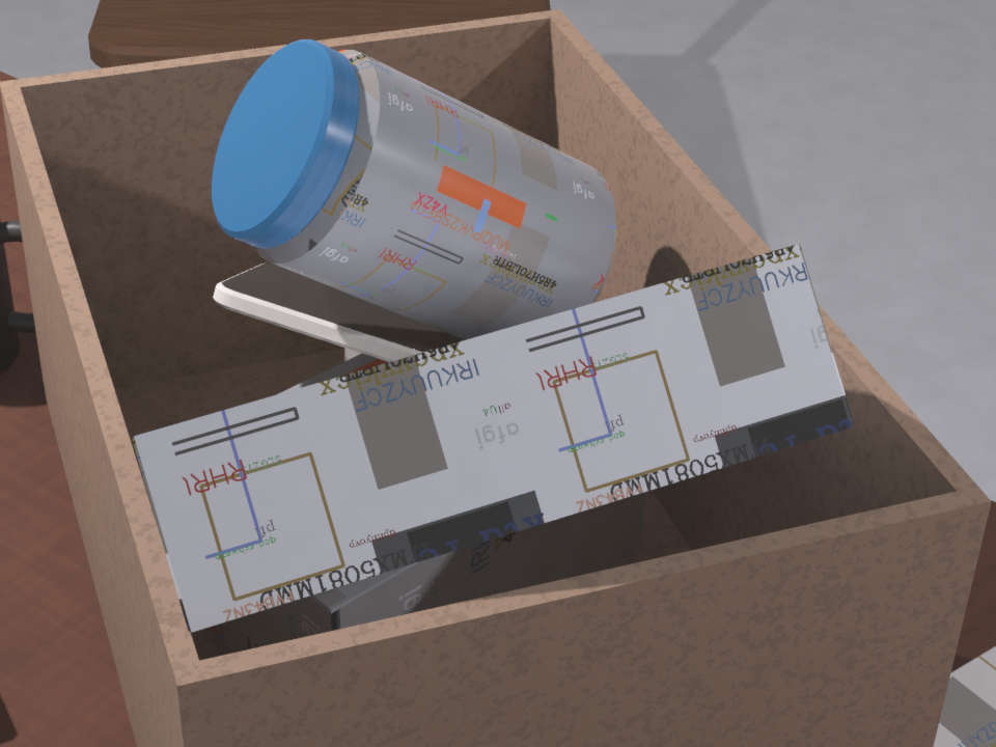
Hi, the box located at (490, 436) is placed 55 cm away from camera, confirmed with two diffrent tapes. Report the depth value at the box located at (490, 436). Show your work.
Distance from the camera = 55.0 cm (your figure)
So the depth is 55.0 cm.
